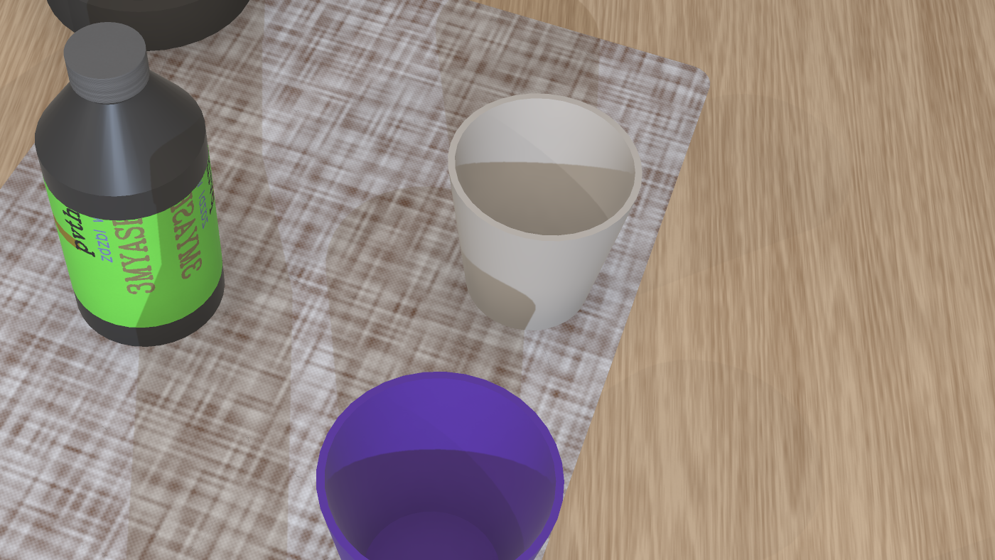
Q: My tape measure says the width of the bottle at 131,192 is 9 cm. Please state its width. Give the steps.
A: Actual span = 9.0 cm (your figure)
No estimate is needed, so the answer is 9.0 cm.
